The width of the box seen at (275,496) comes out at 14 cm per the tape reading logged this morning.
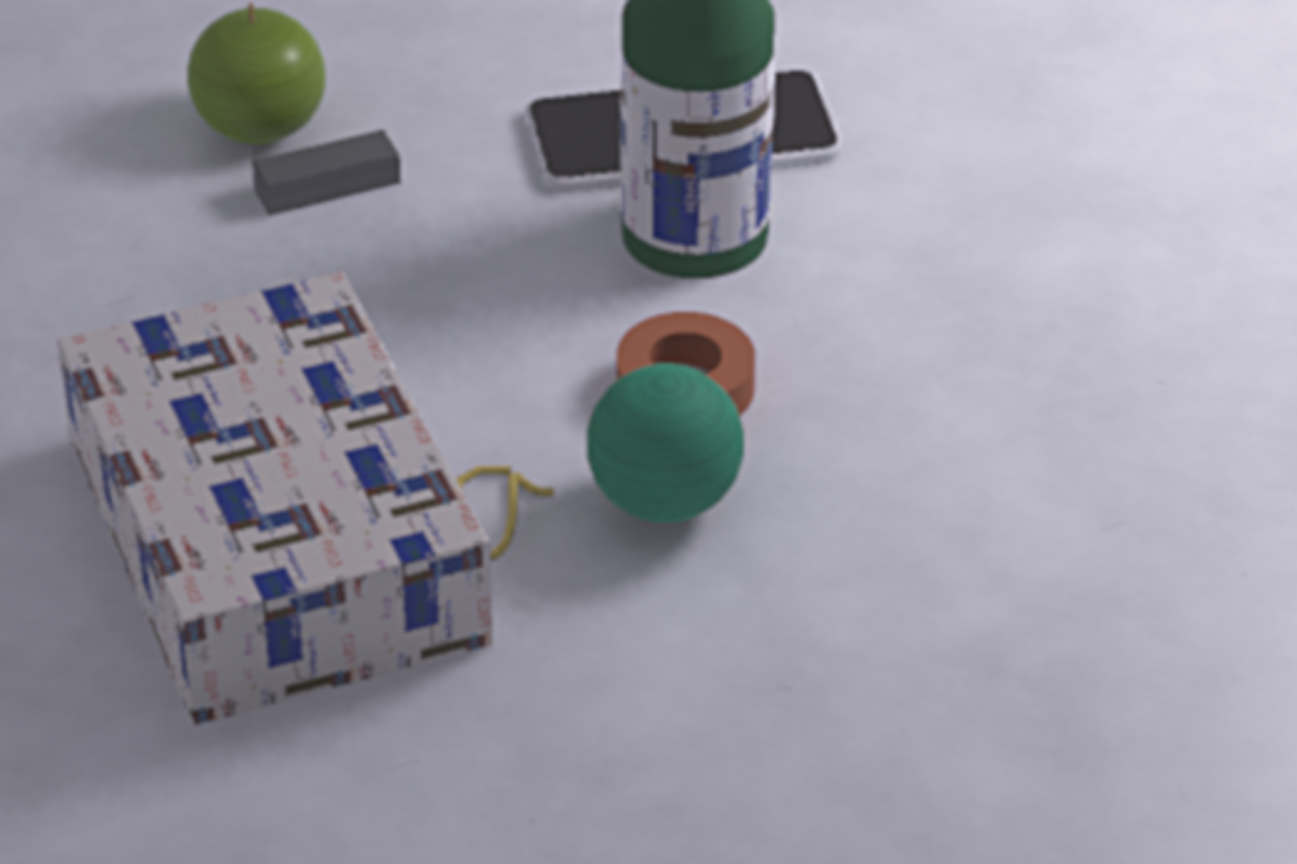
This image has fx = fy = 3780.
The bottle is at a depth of 167 cm.
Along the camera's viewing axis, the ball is 156 cm out.
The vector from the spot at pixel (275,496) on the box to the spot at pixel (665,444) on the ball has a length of 16 cm.
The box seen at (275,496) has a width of 14 cm.
